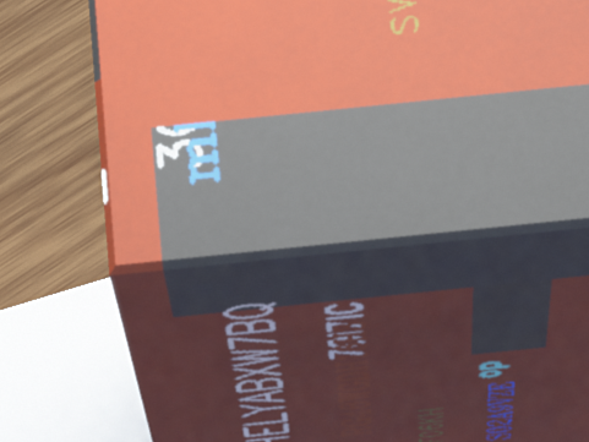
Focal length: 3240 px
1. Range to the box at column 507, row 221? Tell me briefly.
It's about 34.6 cm away.
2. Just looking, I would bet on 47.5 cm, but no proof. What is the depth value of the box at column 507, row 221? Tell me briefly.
Somewhere near 34.6 cm.
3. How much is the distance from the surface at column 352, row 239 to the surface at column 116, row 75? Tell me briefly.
3.2 cm
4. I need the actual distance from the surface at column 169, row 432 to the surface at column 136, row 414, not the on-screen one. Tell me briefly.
It's about 14 cm.
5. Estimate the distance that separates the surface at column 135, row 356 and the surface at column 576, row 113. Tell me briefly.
Straight line: 5.9 cm.
